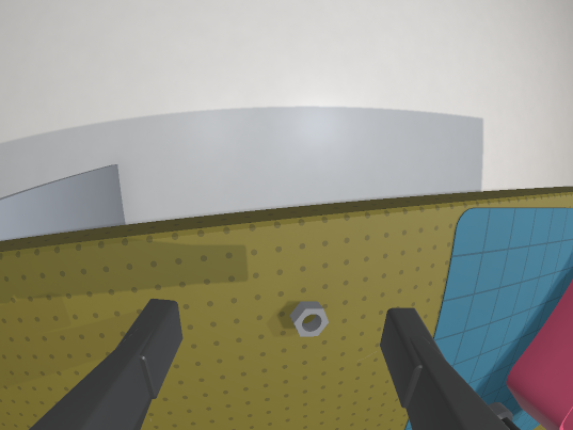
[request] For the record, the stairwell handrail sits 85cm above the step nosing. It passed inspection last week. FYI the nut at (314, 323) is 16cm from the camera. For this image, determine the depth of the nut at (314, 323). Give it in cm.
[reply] Based on your figure, 16cm.
